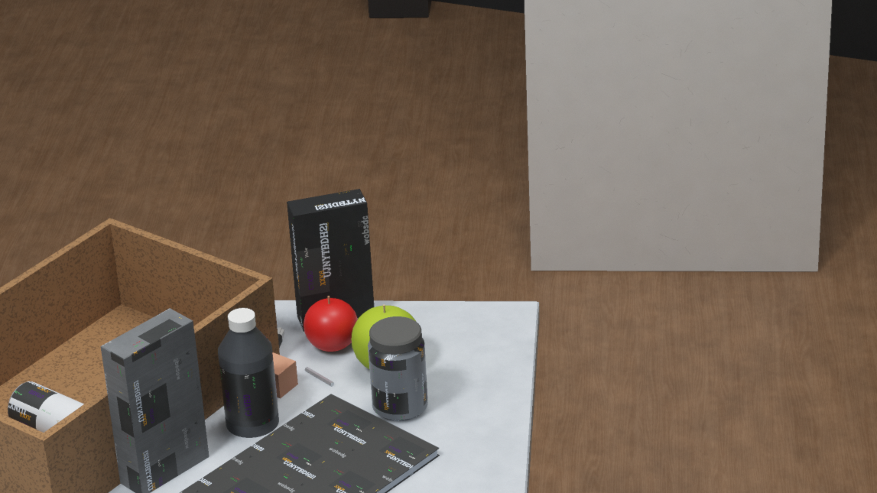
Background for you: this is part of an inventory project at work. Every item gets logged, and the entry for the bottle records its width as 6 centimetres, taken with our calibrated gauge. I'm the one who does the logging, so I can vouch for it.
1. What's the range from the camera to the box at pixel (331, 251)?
264 centimetres from the camera.
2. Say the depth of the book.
That's 243 centimetres.
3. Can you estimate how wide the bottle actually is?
According to the information above, 6 centimetres.
